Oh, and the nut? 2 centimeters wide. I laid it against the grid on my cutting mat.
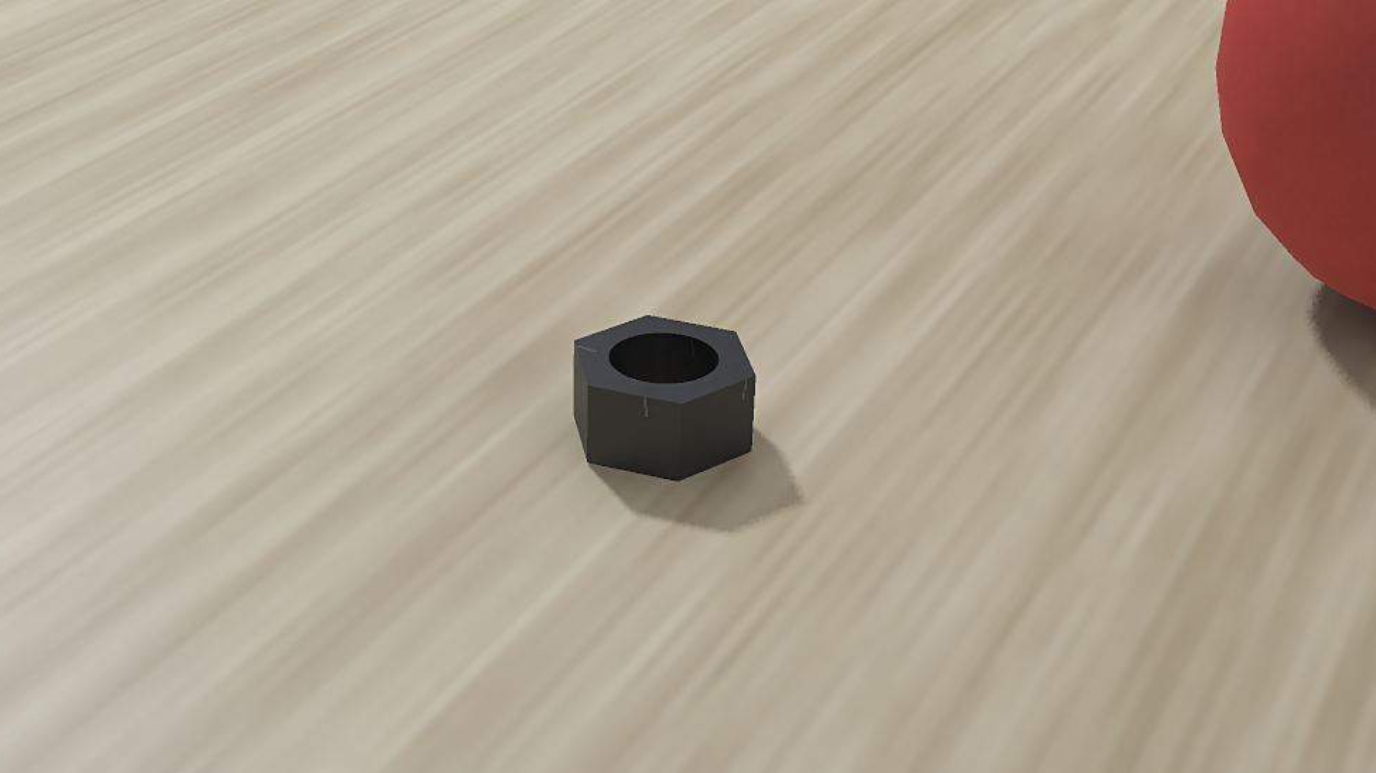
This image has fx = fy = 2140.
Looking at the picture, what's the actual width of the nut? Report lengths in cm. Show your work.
Physical size ~ 2.0 cm, as given
So the width is 2.0 cm.
